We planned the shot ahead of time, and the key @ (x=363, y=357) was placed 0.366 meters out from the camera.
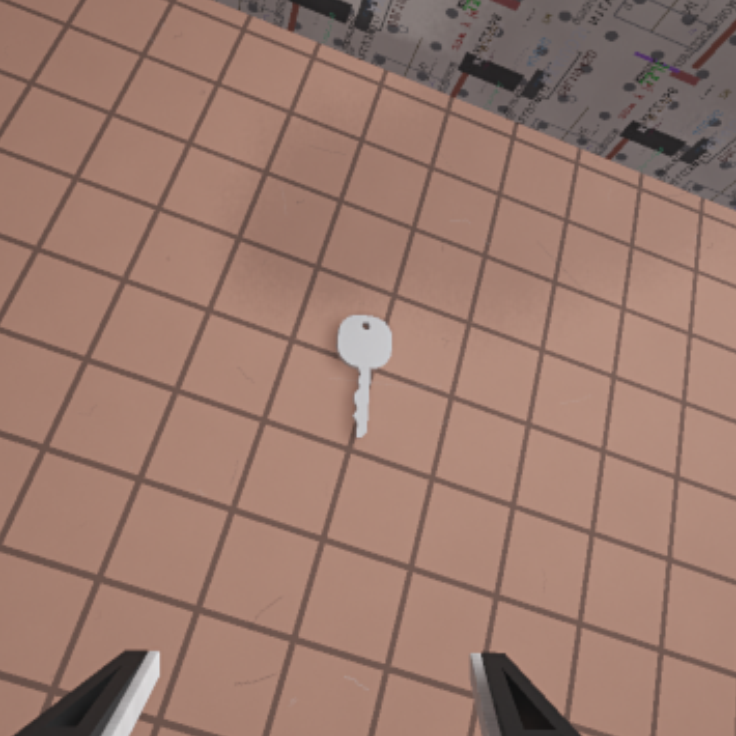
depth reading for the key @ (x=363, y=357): 0.366 meters
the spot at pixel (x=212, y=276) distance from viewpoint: 0.364 meters
